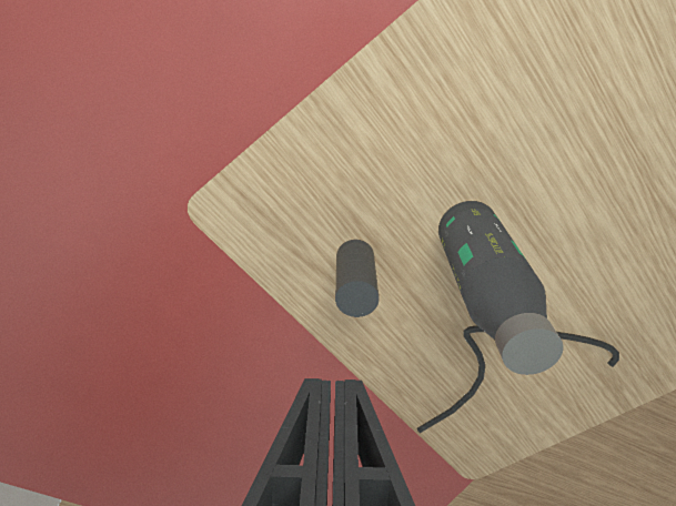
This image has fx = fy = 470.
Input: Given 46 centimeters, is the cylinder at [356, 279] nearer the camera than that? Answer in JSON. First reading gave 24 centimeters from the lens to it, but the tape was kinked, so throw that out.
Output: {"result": true}
